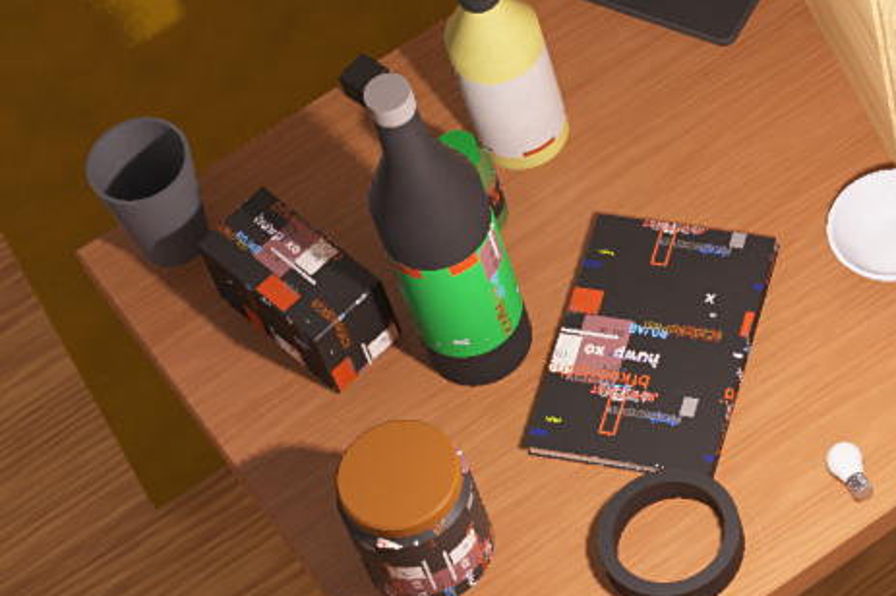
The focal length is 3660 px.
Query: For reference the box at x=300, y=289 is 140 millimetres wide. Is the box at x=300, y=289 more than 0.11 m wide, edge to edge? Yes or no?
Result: yes
